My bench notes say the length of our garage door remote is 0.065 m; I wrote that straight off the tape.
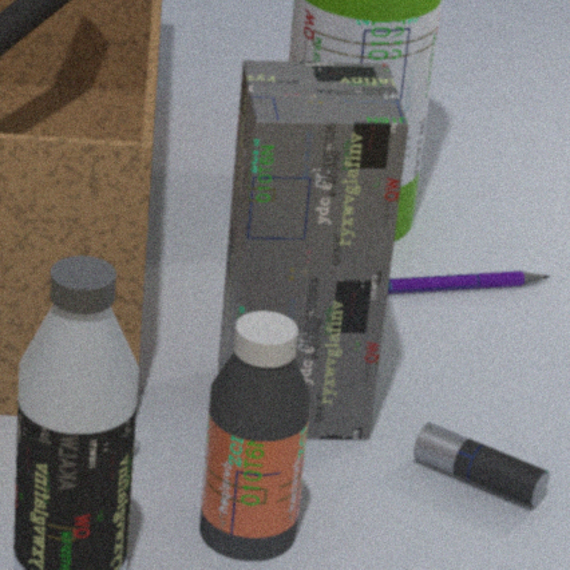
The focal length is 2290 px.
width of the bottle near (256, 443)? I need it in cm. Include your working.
Distance from the camera ~ 112.2 cm
Opposite edges: (208, 432), (305, 440)
Size in pixels = sqrt((305 - 208)**2 + (440 - 432)**2) = 97 px
Actual size = distance from the camera * size in pixels / focal length = 112.2 * 97 / 2290 = 4.8 cm
